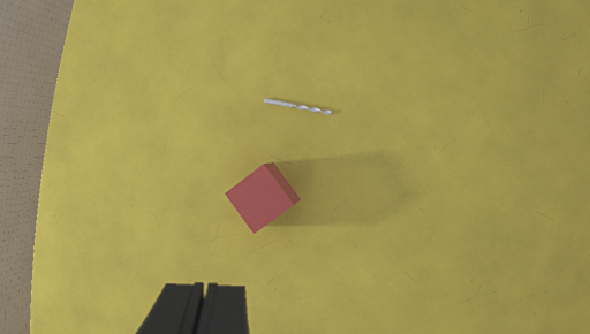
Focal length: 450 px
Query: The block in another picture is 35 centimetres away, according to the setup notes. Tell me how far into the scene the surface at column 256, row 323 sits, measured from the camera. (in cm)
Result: 40 centimetres
